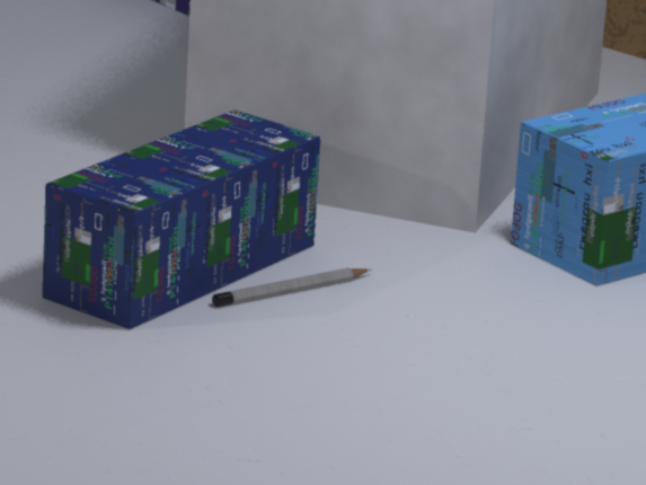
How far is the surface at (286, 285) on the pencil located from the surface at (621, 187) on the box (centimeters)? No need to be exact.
21 cm.
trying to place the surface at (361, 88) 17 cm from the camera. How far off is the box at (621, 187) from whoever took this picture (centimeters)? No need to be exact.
204 cm.
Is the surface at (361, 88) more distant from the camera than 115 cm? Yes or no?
Yes.
